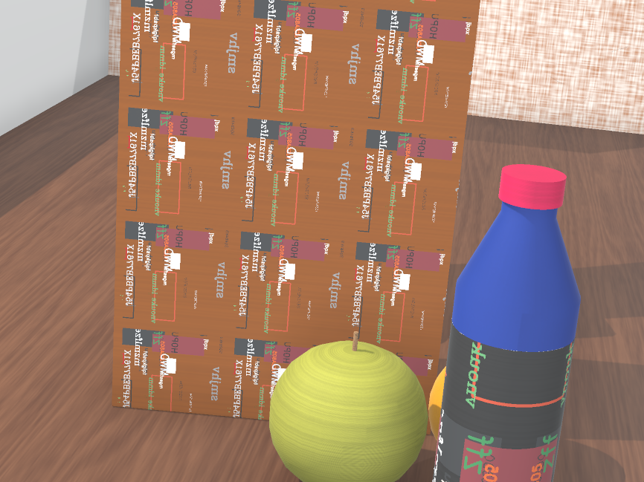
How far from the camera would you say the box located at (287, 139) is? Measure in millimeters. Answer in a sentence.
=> In camera coordinates, the box located at (287, 139) has a depth of 667 millimeters.
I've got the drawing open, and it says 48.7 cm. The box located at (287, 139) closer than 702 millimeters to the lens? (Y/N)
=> Y
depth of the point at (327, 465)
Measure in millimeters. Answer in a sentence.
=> The distance between the lens and the point at (327, 465) is 448 millimeters.
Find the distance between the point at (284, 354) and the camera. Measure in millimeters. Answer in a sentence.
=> Measured from the camera, the point at (284, 354) is 517 millimeters away.
